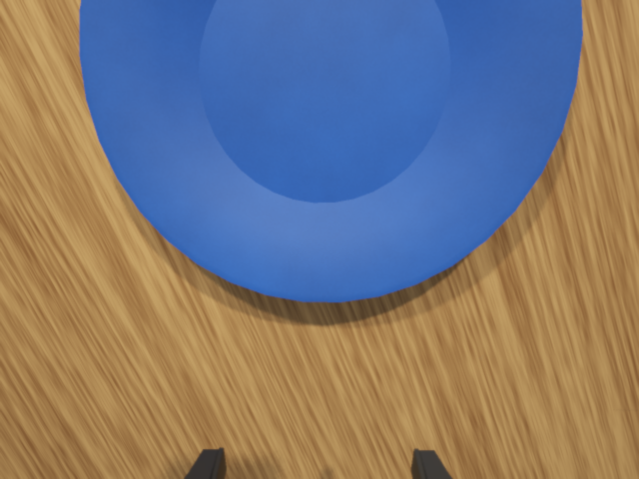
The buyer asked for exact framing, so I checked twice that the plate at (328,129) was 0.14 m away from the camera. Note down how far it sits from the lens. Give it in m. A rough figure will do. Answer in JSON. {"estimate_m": 0.14}
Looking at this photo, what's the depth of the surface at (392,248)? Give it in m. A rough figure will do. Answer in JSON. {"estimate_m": 0.14}
